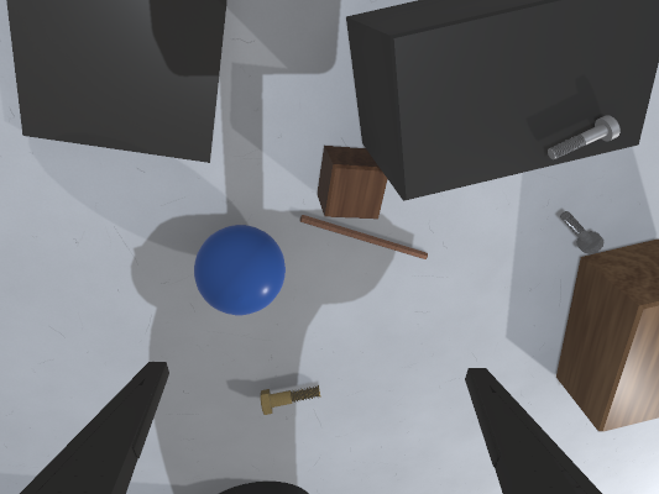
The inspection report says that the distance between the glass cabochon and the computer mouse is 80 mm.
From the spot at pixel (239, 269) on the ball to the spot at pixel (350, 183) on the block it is 56 mm.
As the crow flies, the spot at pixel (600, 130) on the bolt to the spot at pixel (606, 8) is 34 mm.
